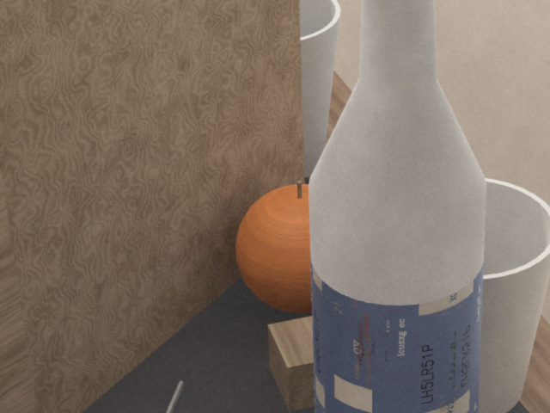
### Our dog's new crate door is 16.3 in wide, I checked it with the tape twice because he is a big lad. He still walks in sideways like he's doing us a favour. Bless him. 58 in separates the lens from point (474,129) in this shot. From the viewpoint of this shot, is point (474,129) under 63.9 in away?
yes

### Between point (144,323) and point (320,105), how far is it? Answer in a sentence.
I get 7.4 in.

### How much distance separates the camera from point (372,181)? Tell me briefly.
Depth: 24.9 in.

